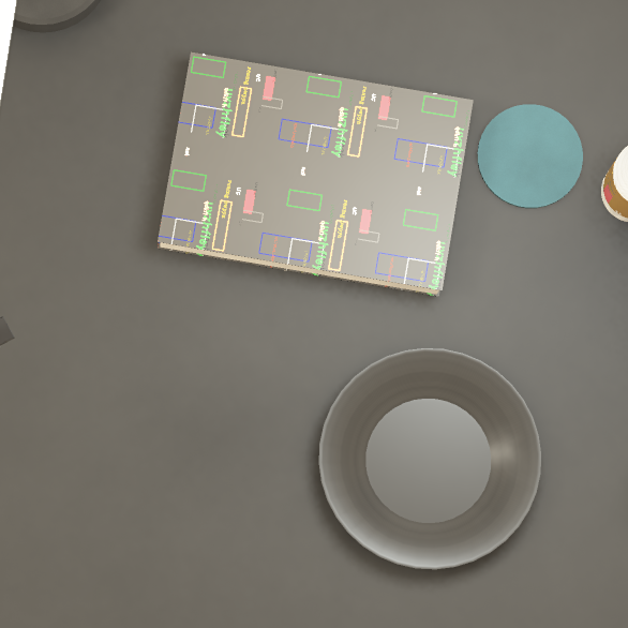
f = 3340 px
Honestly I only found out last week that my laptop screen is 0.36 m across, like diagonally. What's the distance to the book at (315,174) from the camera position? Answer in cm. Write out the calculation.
True span ≈ 16.5 cm
Edge pixels: (298, 271), (332, 76)
Span in pixels = √((332 − 298)² + (271 − 76)²) = 198 px
Depth = focal length × true span / span in pixels = 3340 × 16.5 / 198 = 278.3 cm
